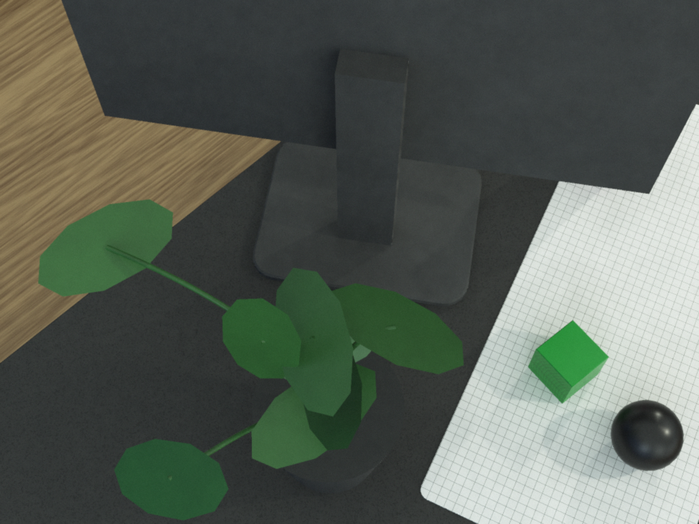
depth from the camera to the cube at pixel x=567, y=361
917 millimetres
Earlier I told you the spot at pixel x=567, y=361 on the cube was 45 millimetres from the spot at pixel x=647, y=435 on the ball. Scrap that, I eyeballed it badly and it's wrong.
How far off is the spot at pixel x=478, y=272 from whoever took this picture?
1013 millimetres
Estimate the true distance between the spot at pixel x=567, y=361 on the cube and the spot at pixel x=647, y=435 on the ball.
96 millimetres
